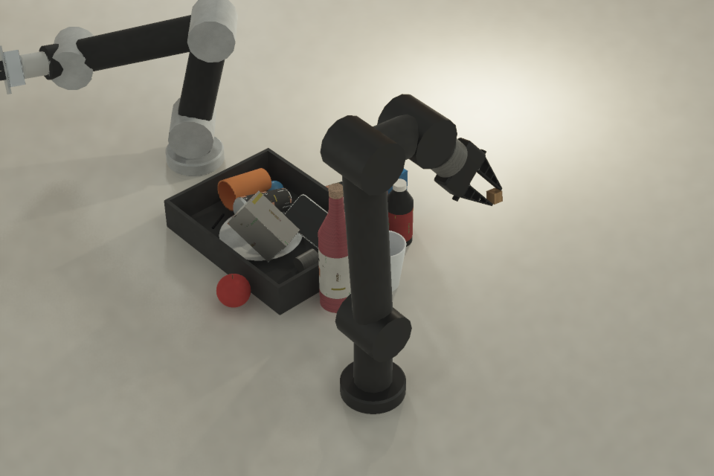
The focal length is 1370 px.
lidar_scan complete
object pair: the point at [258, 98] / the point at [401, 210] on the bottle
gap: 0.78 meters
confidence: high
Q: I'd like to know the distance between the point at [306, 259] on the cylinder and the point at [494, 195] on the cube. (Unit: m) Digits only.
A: 0.58
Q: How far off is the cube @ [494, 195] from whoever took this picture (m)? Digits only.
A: 2.91
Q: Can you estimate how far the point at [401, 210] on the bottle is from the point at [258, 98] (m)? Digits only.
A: 0.78
